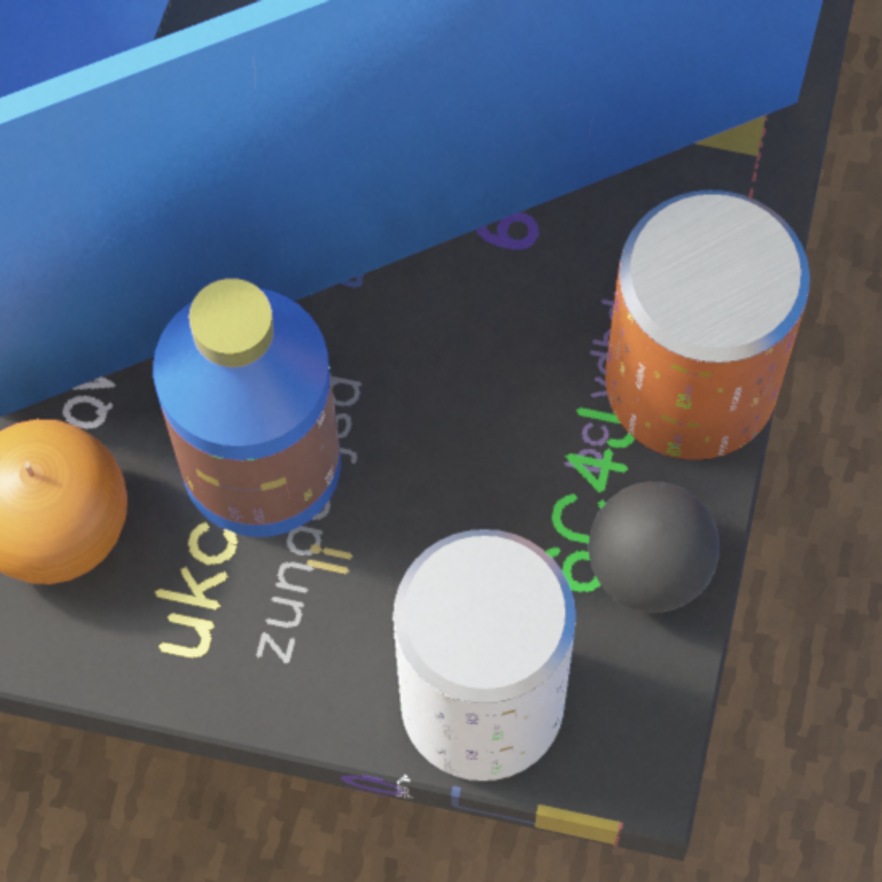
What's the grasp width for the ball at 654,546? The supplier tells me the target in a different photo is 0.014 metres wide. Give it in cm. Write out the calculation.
Distance from the camera ≈ 97.4 cm
Edges: (589, 547), (718, 547)
Span in pixels = 718 - 589 = 129 px
Focal length ≈ 2430 px
Physical span = distance from the camera · span in pixels / focal length = 97.4 · 129 / 2430 = 5.2 cm
